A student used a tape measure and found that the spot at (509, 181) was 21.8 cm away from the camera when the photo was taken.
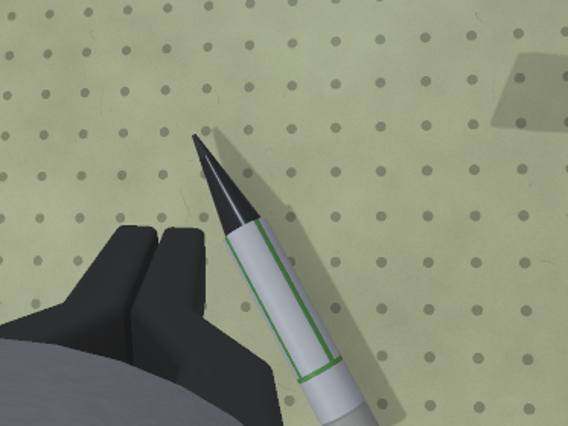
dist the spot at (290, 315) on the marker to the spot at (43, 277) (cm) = 9.4
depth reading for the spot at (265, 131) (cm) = 23.3
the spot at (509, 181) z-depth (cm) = 21.8
